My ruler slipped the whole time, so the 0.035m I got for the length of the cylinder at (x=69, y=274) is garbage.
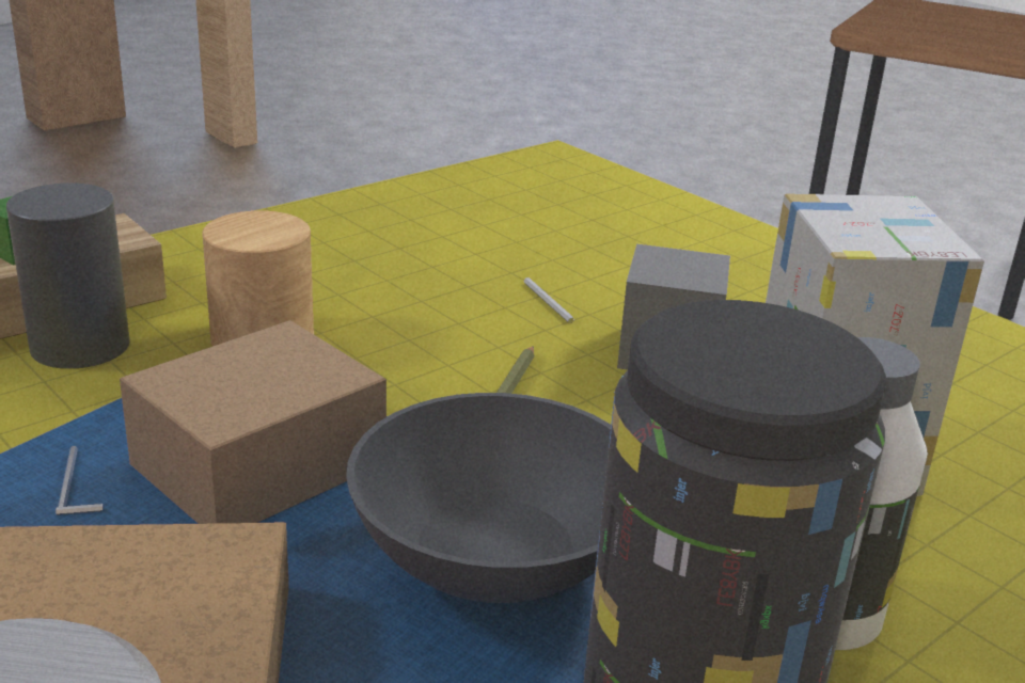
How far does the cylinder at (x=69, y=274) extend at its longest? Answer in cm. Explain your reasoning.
Depth ~ 60.7 cm
Edge pixels: (57, 184), (80, 367)
Apparent span = sqrt((80 - 57)**2 + (367 - 184)**2) = 184 px
Focal length ~ 1170 px
Physical span = depth * apparent span / focal length = 60.7 * 184 / 1170 = 9.5 cm
